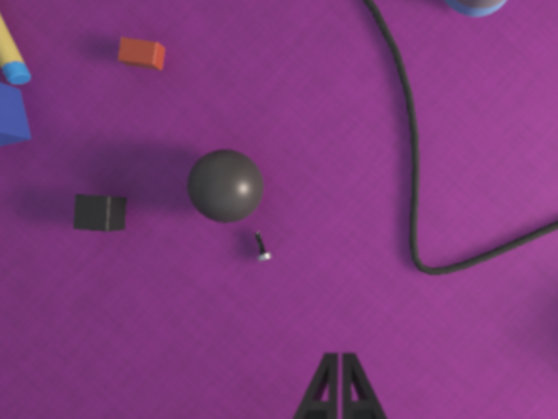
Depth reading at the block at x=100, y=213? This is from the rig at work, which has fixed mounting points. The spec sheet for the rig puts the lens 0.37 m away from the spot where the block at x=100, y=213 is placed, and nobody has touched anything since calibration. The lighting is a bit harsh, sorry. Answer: 0.37 m
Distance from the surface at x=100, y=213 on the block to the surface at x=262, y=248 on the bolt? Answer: around 0.126 m
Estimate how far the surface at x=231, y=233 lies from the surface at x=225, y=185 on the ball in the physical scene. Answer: around 0.067 m
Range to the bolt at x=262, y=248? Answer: around 0.367 m
